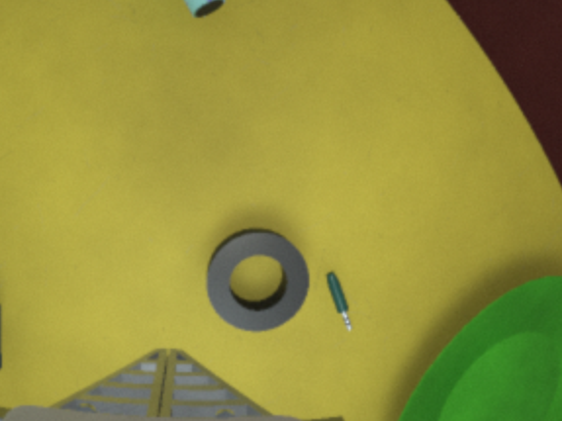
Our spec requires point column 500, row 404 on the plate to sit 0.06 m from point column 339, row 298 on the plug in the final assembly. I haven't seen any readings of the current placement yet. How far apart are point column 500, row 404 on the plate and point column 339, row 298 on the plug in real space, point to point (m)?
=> 0.184 m.
